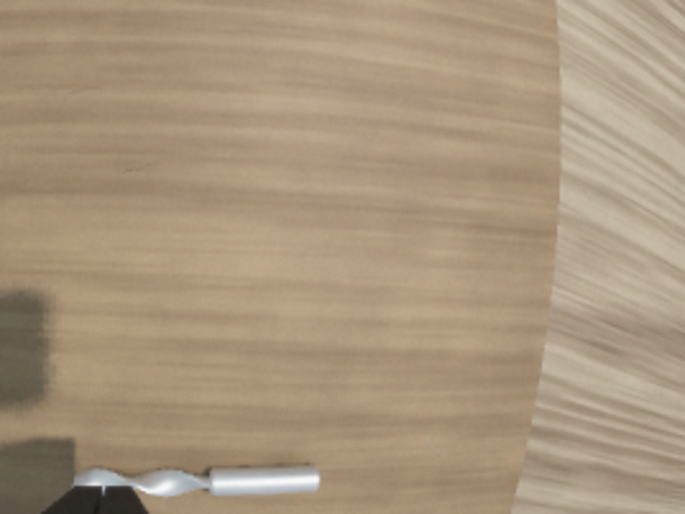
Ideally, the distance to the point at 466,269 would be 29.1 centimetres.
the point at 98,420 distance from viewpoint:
20 centimetres.
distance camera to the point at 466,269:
23.5 centimetres.
